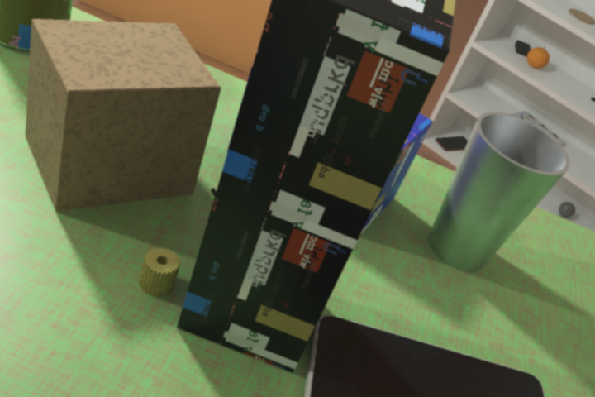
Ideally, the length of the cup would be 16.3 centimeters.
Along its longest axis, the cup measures 12.1 centimeters.
